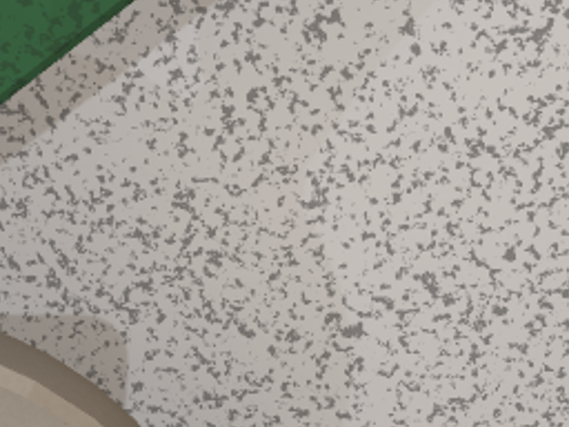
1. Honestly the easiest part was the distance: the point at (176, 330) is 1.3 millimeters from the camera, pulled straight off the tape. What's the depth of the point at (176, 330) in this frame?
About 176 millimeters, going by the photo. Is 1.3 millimeters a typo?
